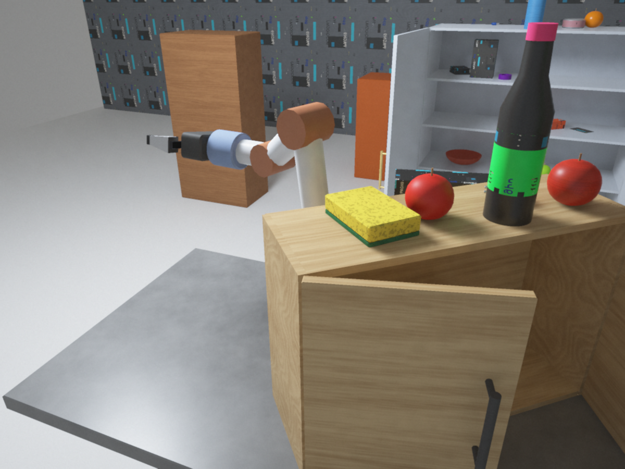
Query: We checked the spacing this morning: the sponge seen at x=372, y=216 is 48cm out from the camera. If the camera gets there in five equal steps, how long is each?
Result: 9.6cm.
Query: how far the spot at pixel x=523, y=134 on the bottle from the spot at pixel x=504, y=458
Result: 37.2cm.
